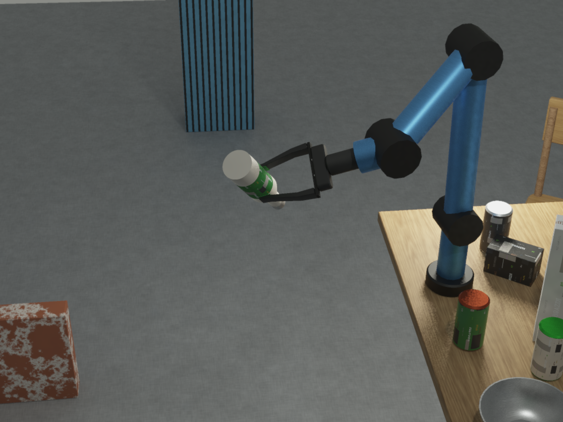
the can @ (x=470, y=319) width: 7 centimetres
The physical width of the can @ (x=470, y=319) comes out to 7 centimetres.
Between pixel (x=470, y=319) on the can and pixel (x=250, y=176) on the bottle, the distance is 61 centimetres.
